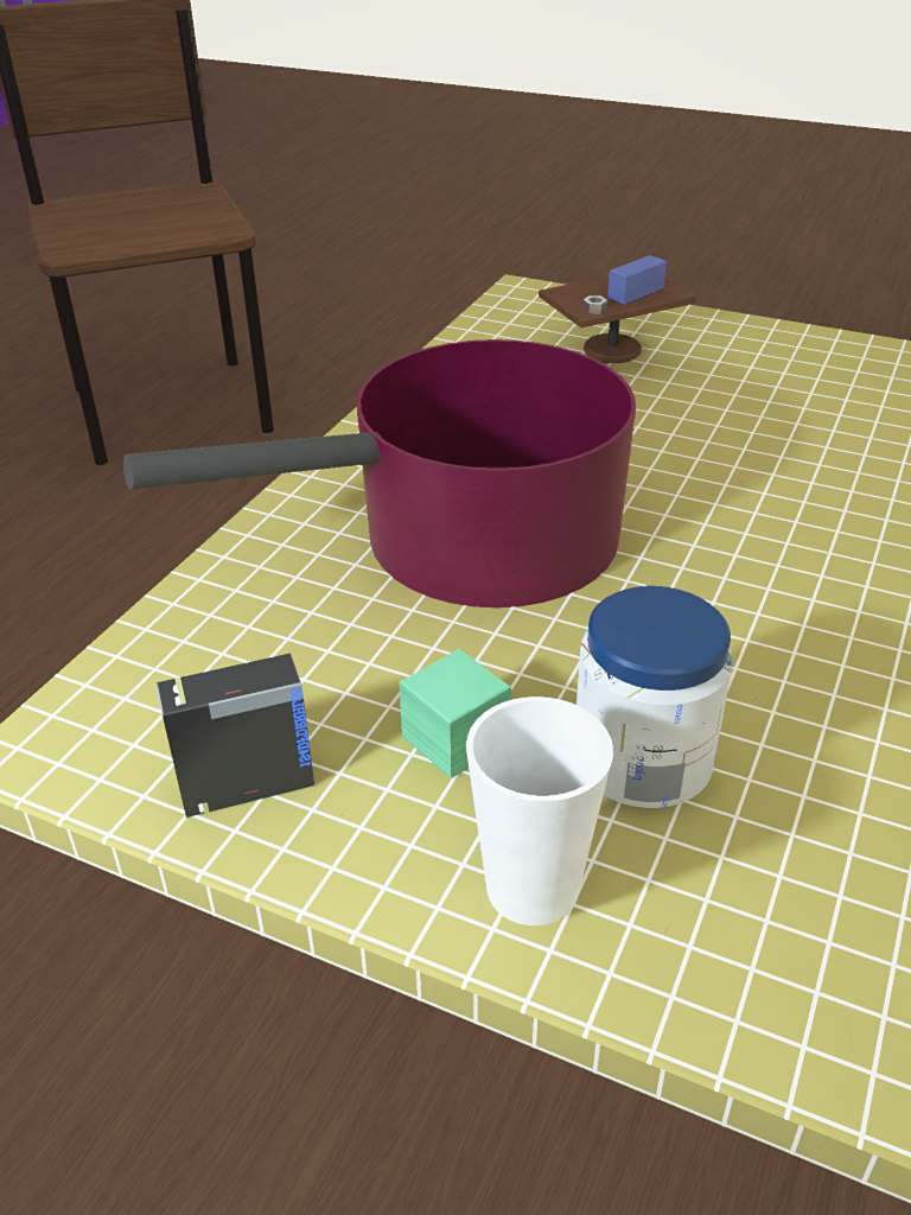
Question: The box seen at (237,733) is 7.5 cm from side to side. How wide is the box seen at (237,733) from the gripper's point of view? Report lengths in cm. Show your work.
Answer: True size ≈ 7.5 cm (as stated)
No estimate is needed, so the answer is 7.5 cm.
